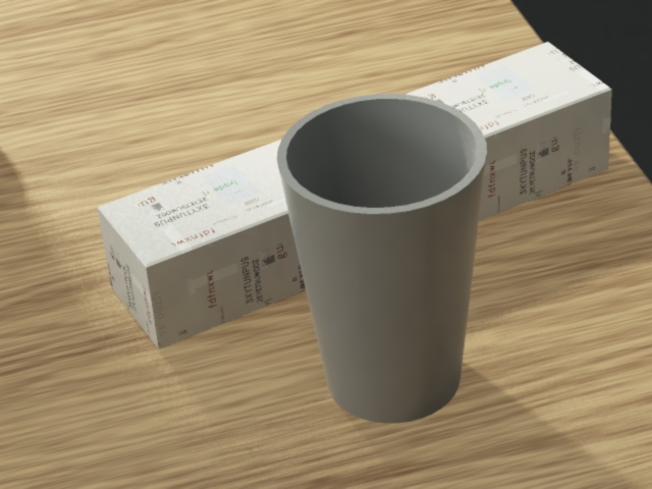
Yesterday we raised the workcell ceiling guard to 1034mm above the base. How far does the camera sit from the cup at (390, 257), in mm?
548
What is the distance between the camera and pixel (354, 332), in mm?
574
